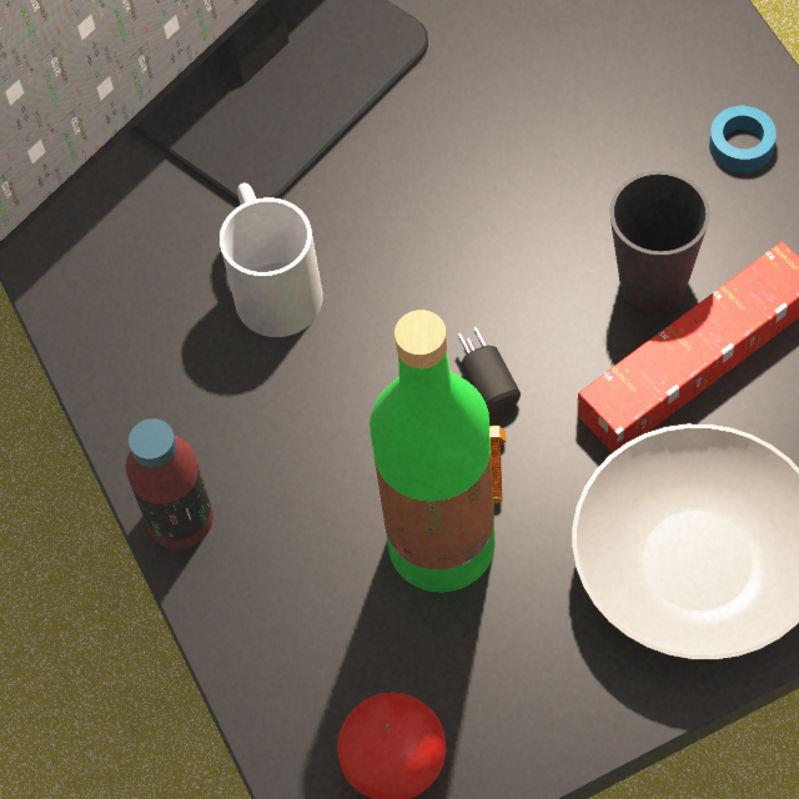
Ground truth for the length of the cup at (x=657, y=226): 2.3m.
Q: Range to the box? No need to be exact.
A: 1.5m
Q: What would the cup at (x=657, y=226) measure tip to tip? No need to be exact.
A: Roughly 0.1m. The 2.3m figure must have the wrong number or unit.
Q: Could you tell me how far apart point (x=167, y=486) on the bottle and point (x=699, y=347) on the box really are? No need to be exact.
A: 0.4m
